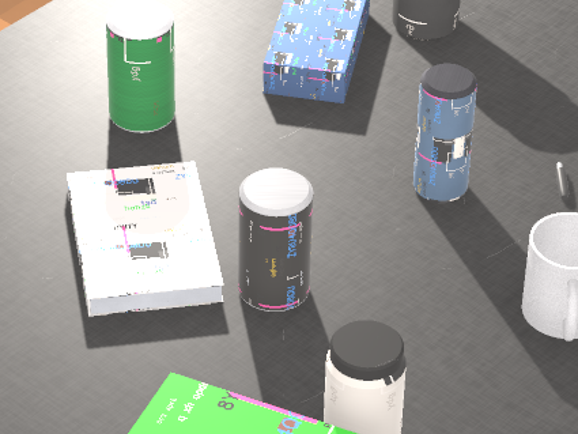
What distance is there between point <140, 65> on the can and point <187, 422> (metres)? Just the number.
0.46
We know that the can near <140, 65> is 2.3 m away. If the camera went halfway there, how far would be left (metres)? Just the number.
1.15
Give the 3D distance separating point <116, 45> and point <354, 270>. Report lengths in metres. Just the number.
0.32
